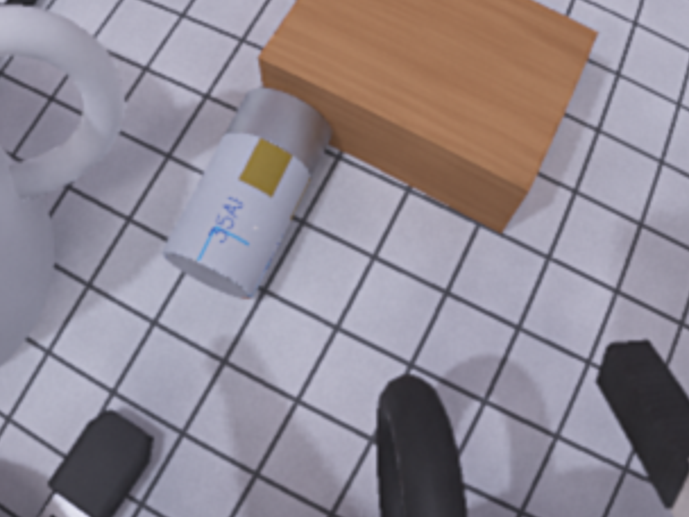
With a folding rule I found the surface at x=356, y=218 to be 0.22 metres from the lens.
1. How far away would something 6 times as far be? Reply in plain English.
Going by the figure you gave, it's 1.32 metres.
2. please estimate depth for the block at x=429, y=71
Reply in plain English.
The camera sees the block at x=429, y=71 at a depth of 0.195 metres.
